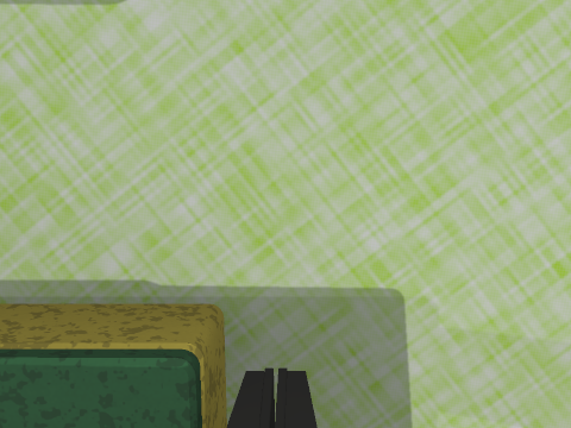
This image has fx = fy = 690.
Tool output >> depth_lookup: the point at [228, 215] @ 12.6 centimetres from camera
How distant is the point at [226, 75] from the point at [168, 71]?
1 centimetre
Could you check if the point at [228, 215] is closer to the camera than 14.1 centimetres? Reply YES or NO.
YES
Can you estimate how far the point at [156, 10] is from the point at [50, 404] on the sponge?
6.7 centimetres
